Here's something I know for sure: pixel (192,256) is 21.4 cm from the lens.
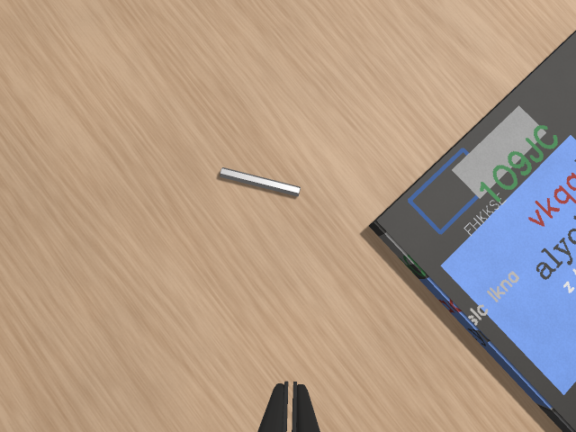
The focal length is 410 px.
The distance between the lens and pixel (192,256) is 21.4 cm.
